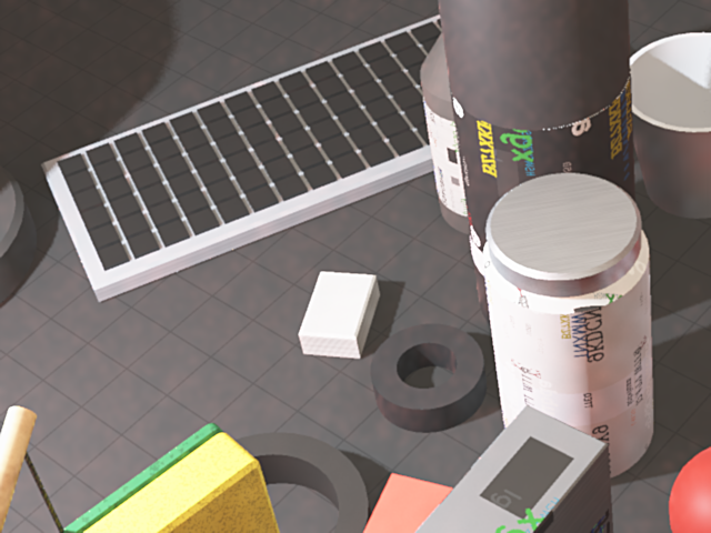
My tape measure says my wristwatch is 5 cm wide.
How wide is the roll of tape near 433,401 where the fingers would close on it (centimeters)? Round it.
6

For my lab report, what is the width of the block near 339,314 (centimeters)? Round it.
3

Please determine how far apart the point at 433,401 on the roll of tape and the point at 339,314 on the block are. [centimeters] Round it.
9

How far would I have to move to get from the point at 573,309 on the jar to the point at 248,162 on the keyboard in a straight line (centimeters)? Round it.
33

